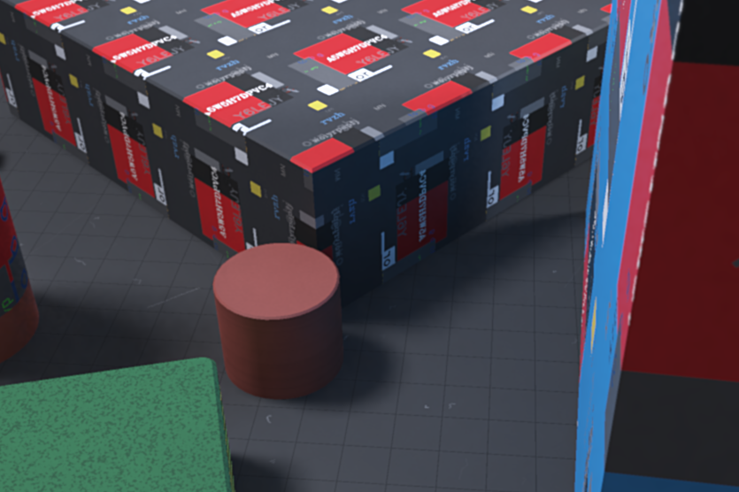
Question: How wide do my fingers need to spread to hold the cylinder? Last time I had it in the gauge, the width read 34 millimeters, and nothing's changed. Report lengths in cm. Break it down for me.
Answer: Real size = 3.4 cm, as given
There's nothing to calculate: the width is 3.4 cm.
